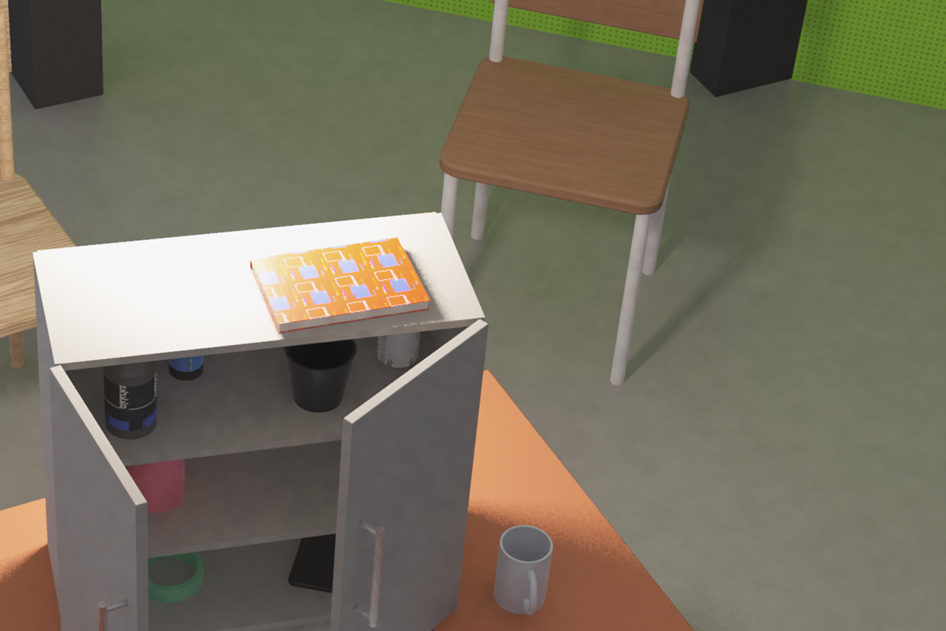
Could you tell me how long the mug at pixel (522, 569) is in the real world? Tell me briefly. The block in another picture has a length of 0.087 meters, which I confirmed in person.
Maybe 0.12 meters.
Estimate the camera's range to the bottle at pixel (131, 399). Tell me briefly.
About 2.77 meters.
